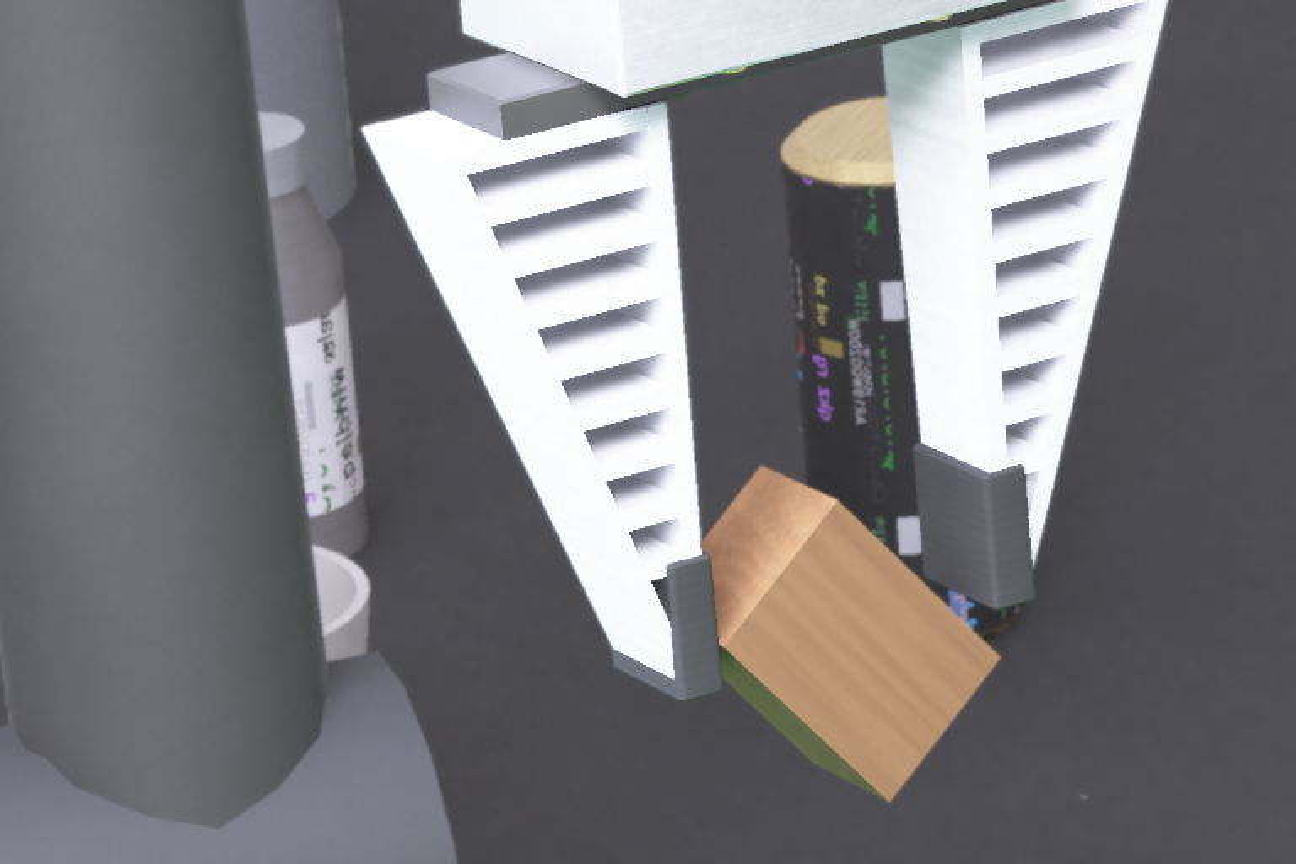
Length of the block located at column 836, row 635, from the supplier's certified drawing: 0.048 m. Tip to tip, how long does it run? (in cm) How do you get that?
Actual size = 4.8 cm (given)
There's nothing to calculate: the length is 4.8 cm.
